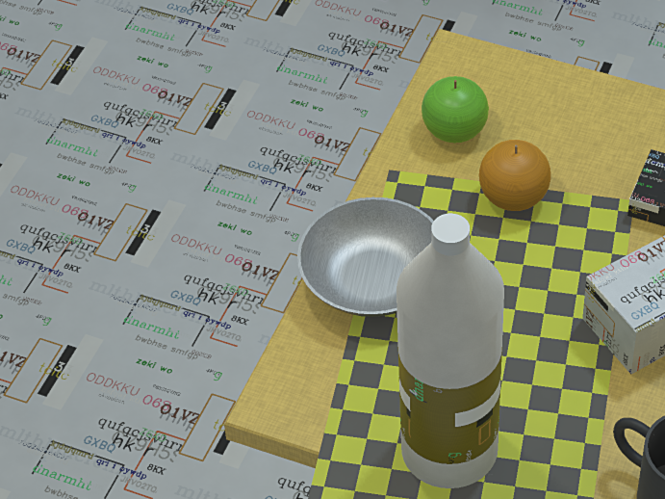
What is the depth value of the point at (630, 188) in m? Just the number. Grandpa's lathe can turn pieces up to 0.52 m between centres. 1.91
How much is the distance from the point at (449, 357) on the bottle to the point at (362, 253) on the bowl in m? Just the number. 0.34
